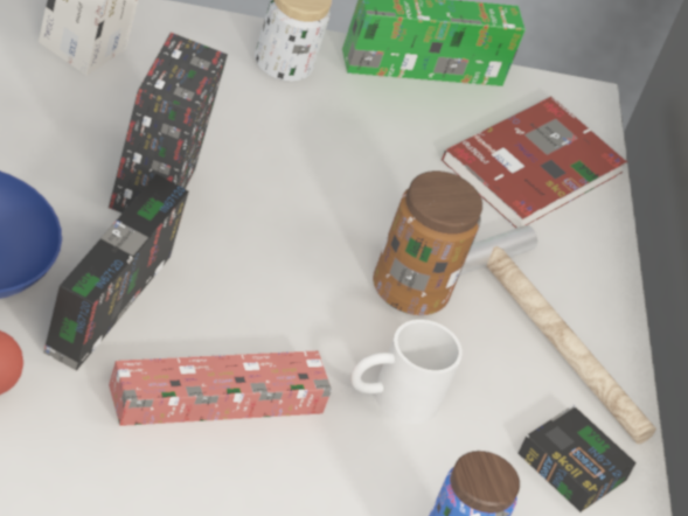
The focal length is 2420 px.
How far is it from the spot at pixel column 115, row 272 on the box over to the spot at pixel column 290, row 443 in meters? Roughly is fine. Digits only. 0.2
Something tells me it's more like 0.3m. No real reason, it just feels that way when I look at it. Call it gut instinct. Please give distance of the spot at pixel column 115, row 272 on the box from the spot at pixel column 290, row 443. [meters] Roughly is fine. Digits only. 0.2
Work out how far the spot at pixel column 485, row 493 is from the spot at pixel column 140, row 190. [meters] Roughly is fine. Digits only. 0.5
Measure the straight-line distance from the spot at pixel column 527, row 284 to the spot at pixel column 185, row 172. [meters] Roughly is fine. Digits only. 0.4
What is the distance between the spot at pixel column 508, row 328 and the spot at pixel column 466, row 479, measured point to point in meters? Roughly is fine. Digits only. 0.4
